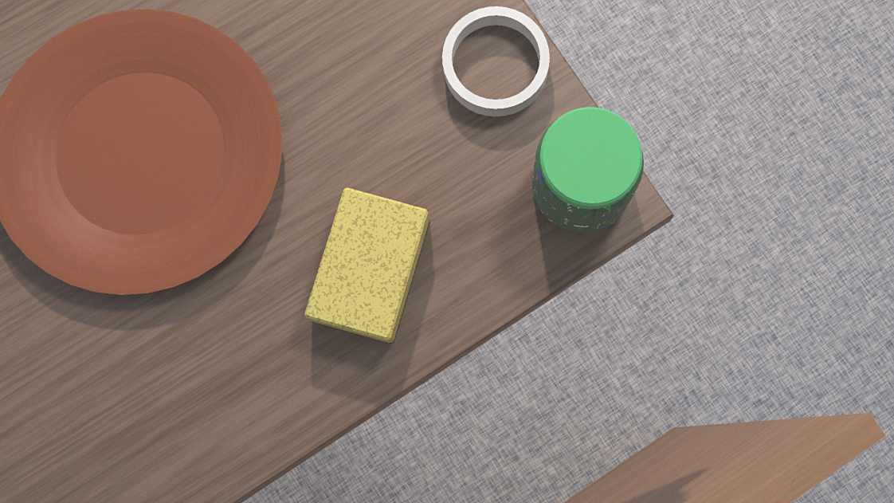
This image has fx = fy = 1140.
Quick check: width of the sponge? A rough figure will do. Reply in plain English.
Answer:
In reality, the sponge is 8 centimetres wide.
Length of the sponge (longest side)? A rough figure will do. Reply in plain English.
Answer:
The true length of the sponge, not its pixel size, is 11 centimetres.
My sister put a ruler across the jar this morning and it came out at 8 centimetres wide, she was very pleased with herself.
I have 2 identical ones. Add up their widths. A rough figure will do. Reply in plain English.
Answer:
It works out to 16 centimetres.
